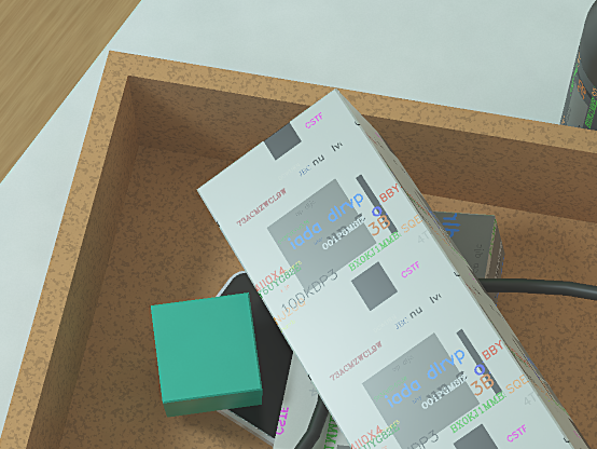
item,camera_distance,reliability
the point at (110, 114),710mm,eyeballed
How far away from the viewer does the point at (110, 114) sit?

923mm

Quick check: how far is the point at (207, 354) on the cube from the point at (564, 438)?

194mm

